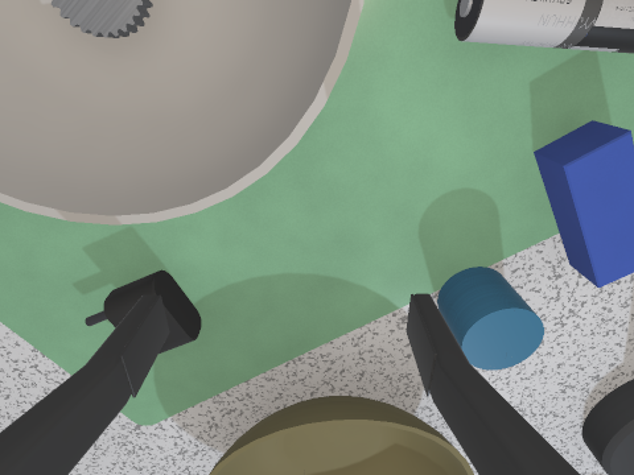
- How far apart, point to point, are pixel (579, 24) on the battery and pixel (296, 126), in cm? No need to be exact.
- 9 centimetres
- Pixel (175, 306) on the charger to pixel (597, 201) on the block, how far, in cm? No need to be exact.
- 18 centimetres
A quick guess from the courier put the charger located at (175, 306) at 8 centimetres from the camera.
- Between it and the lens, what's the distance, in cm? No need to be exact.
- 17 centimetres
